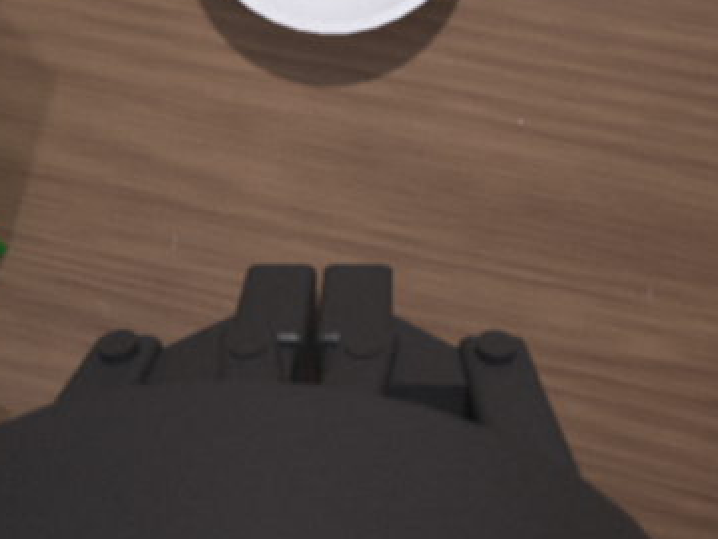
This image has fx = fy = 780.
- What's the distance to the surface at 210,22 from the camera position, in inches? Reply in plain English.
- It's roughly 9.7 inches from the lens.
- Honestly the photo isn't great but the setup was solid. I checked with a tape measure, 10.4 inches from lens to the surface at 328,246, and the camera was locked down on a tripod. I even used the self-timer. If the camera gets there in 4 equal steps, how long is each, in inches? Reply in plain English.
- That would be 2.6 inches.
